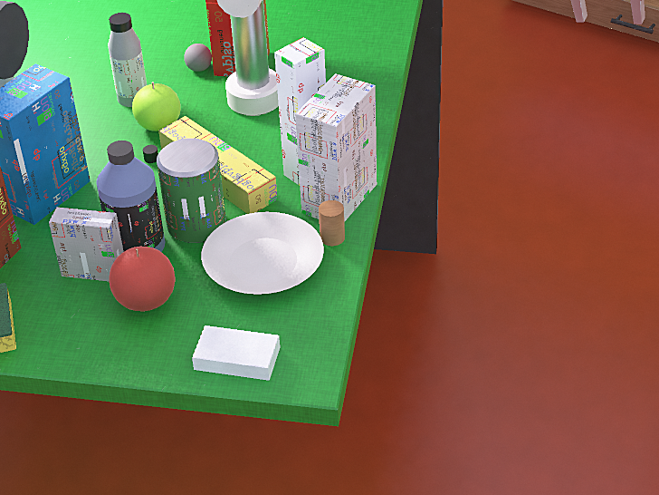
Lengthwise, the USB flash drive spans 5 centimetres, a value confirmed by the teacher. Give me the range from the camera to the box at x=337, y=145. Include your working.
Real size ~ 15.0 cm
Edge pixels: (334, 74), (336, 200)
Apparent size = sqrt((336 - 334)**2 + (200 - 74)**2) = 126 px
Focal length ~ 1290 px
Depth = focal length * real size / apparent size = 1290 * 15.0 / 126 = 153.6 cm
